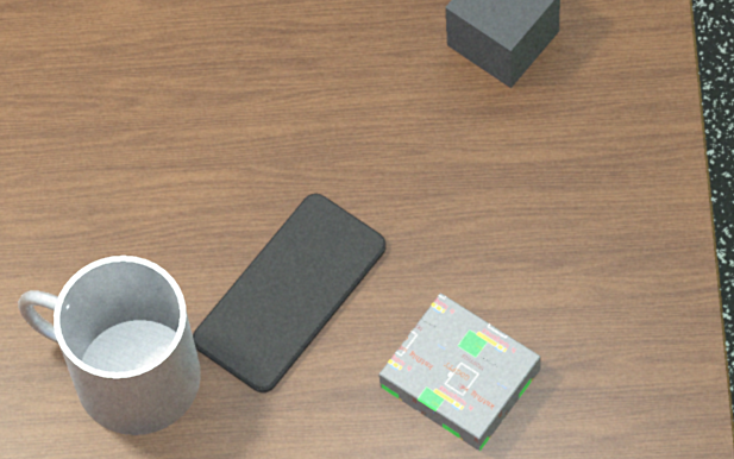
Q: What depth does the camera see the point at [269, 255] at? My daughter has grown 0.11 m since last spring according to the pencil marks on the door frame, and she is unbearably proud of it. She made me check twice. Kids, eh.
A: 2.2 m.
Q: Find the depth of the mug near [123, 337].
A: 2.19 m.
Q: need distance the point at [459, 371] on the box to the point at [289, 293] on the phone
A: 0.14 m.
